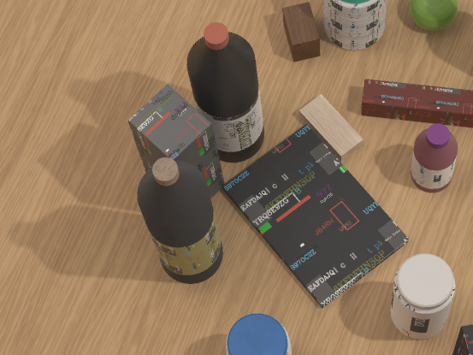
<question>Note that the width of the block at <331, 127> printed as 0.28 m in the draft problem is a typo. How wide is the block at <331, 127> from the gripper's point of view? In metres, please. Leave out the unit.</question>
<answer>0.04</answer>
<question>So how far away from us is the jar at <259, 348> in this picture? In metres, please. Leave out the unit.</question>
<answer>1.67</answer>
